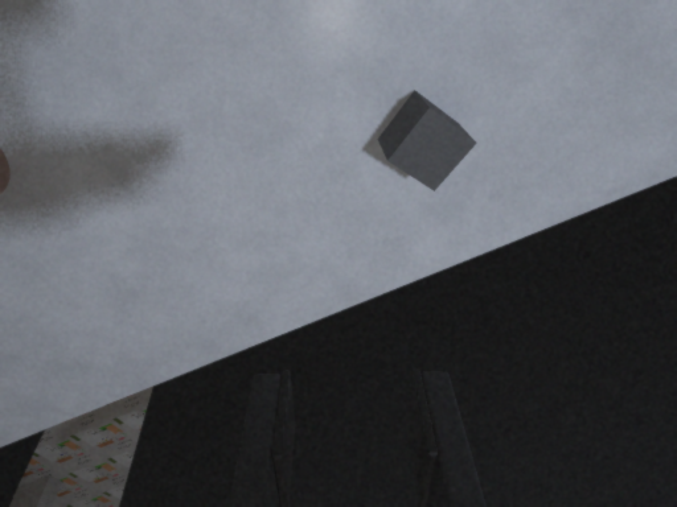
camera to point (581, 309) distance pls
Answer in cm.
79.1 centimeters

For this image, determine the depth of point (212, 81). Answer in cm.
39 centimeters

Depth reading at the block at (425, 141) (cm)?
38.9 centimeters

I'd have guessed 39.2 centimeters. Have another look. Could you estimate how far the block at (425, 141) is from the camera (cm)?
38.9 centimeters

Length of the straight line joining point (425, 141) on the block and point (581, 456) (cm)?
53 centimeters

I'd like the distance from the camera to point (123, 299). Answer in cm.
52.5 centimeters

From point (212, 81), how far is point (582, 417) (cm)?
68.4 centimeters

